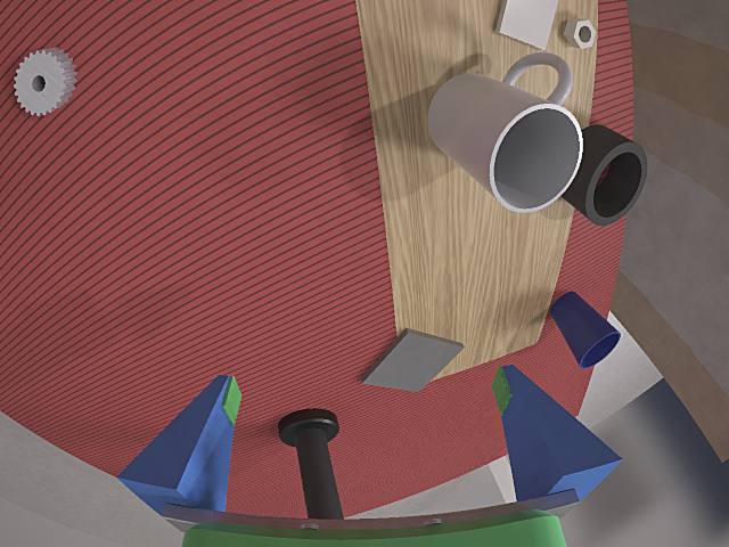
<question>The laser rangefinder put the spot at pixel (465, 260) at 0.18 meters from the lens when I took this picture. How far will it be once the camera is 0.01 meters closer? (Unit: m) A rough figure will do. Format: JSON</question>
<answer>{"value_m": 0.17}</answer>
